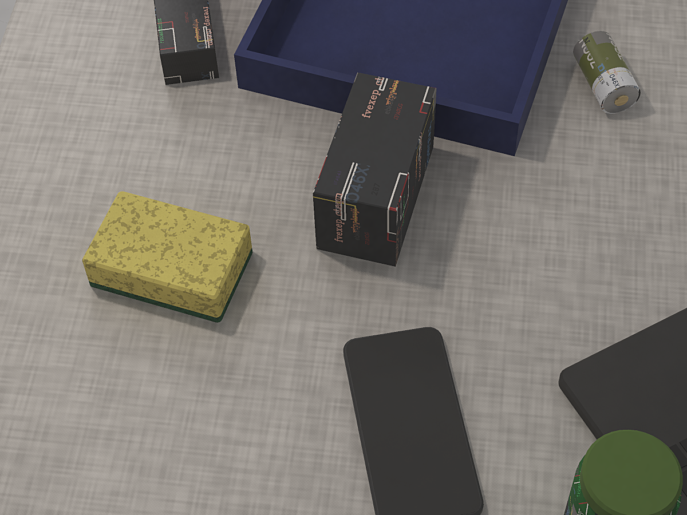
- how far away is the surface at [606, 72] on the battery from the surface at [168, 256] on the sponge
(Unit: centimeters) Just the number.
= 37.5
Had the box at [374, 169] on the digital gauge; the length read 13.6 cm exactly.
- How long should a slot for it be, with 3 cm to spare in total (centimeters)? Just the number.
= 16.6
